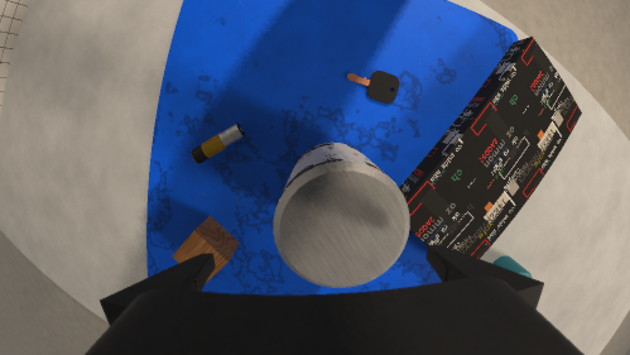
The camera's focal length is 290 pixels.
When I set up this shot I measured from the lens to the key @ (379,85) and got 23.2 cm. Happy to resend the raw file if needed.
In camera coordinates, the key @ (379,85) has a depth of 23.2 cm.
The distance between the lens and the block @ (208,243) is 22.7 cm.
